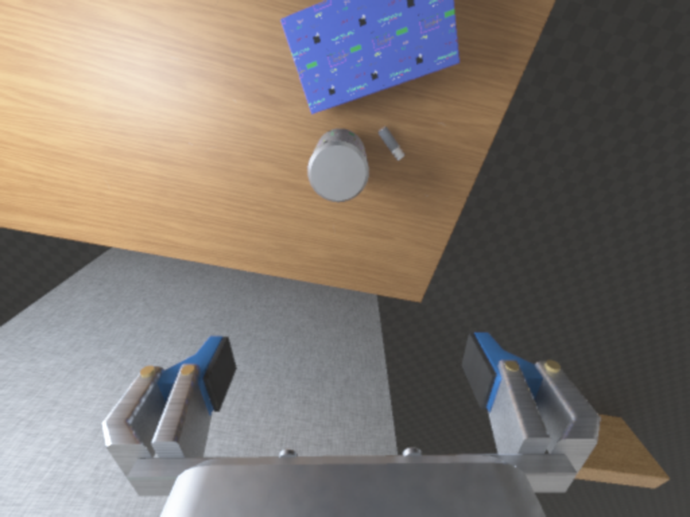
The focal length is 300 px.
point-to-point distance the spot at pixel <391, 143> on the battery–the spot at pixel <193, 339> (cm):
63.7
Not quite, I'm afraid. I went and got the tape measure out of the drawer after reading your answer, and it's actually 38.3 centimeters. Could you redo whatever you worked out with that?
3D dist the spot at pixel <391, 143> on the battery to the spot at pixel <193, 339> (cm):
38.3
